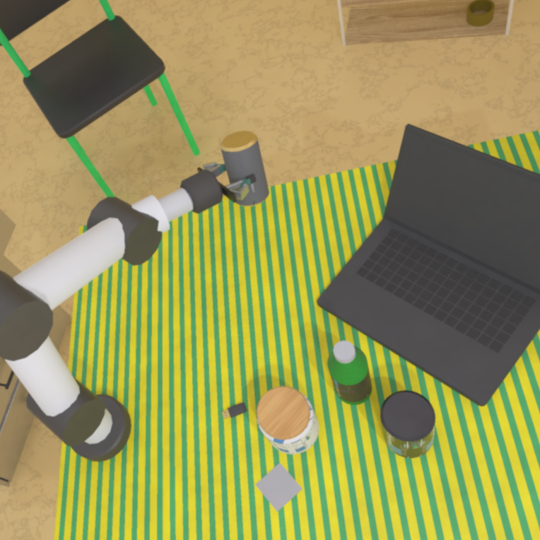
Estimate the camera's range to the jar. 935 millimeters
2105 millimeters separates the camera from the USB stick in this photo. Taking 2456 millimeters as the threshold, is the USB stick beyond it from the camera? No
